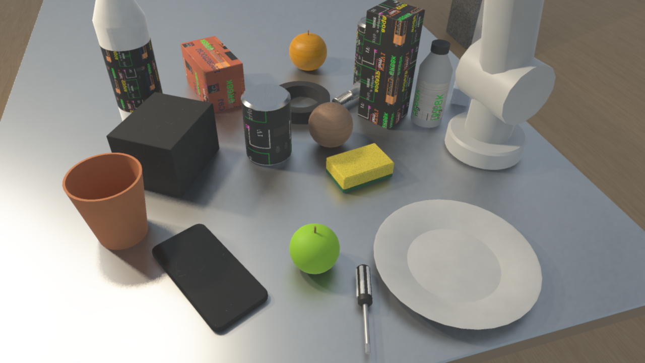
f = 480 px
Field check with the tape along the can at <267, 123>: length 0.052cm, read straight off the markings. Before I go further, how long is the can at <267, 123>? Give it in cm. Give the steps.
0.052cm can't be right, so I'll go by the picture.
Distance ≈ 74.0 cm
Edges: (265, 83), (267, 165)
Size in the image = √((267 - 265)² + (165 - 83)²) = 82 px
Physical size = distance · size in the image / focal length = 74.0 · 82 / 480 = 12.6 cm
